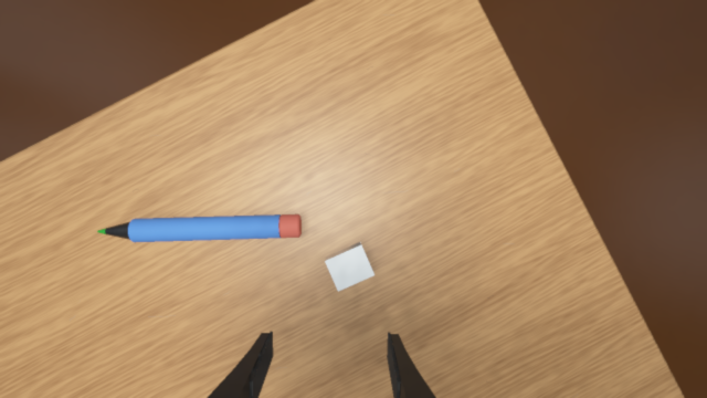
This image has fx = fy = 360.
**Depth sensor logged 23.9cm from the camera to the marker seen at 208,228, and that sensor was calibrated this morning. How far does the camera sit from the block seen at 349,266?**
24.1cm

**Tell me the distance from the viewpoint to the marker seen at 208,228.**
23.9cm

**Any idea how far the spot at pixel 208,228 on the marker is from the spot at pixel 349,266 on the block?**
9.7cm

